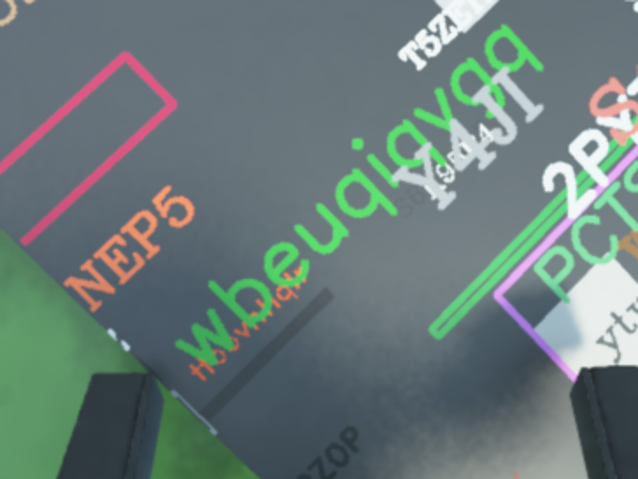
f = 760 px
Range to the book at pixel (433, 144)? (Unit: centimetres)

13.7 cm

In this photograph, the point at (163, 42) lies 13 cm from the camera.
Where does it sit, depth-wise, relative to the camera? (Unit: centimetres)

13 cm

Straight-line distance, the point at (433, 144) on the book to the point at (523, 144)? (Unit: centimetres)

1.7 cm

